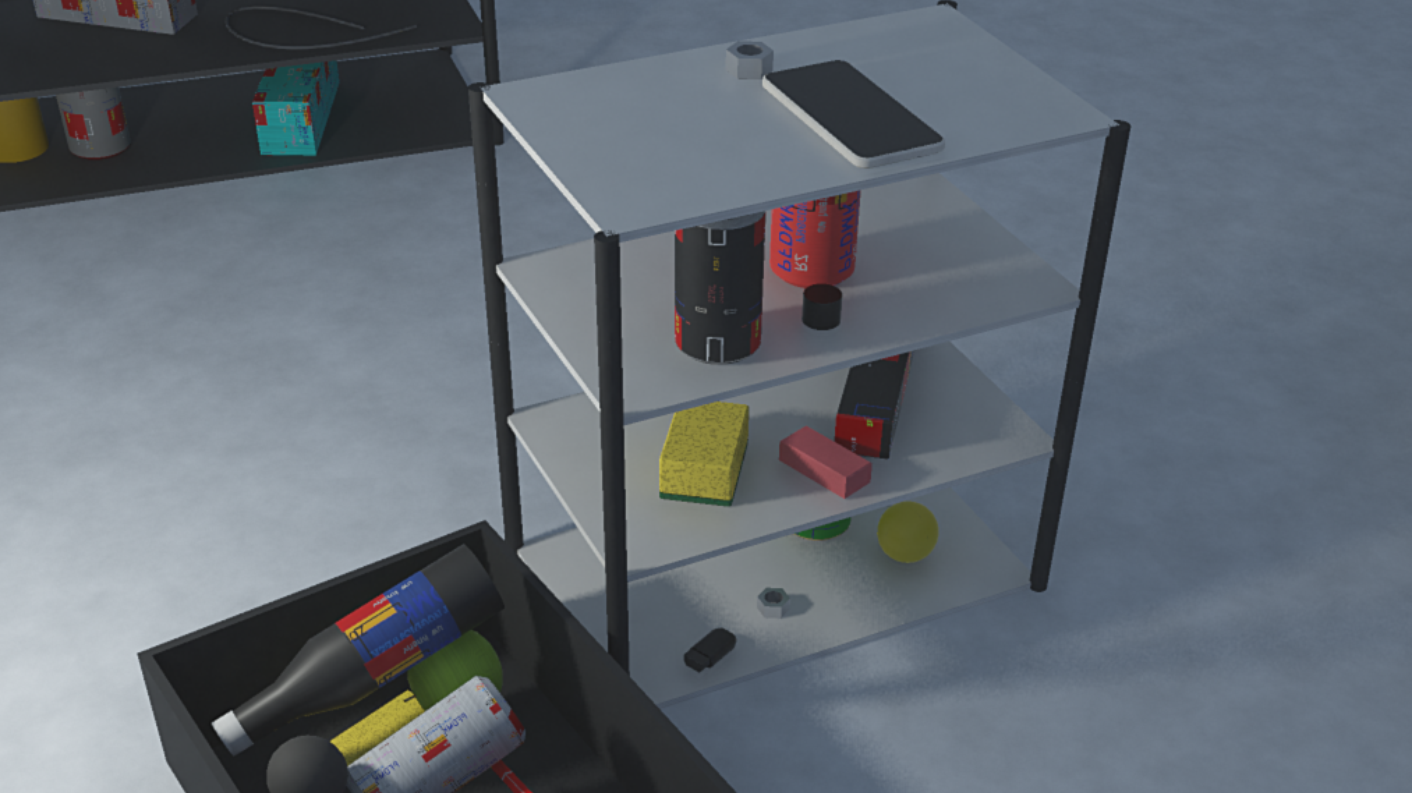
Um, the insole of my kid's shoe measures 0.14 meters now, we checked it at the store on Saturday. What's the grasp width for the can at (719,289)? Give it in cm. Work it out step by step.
Distance ≈ 128.7 cm
Edges: (675, 287), (763, 287)
Apparent size = 763 − 675 = 88 px
Focal length ≈ 1750 px
Real size = distance × apparent size / focal length = 128.7 × 88 / 1750 = 6.5 cm
